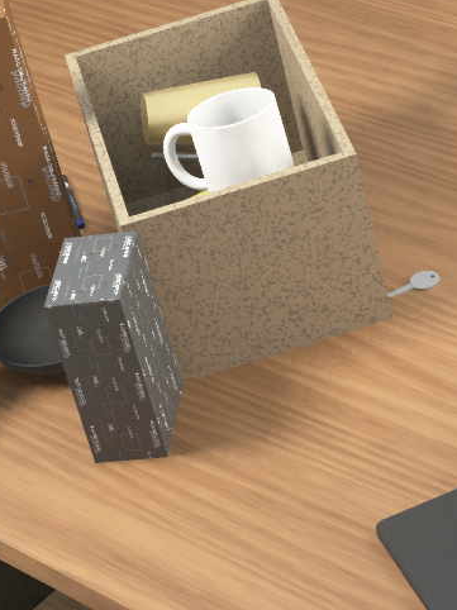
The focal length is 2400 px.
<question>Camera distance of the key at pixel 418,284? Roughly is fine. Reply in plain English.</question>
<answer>It's 2.1 m away.</answer>
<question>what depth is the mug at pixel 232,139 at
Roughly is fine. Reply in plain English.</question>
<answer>It's roughly 2 m from the lens.</answer>
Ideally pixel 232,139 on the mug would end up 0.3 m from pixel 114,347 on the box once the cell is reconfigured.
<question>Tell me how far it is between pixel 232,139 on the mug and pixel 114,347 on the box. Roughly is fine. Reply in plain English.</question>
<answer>I'd say 0.2 m.</answer>
